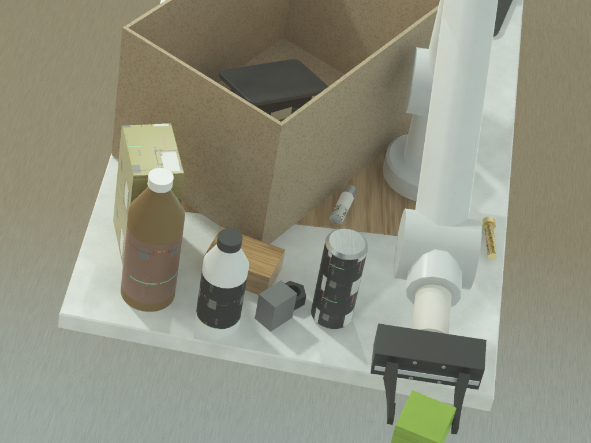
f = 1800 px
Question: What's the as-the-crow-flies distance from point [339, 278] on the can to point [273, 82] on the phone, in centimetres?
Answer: 39 centimetres

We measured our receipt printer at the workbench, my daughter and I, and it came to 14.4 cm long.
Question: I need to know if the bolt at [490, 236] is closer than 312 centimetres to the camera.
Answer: yes

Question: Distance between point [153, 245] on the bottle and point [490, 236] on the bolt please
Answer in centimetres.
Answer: 50 centimetres

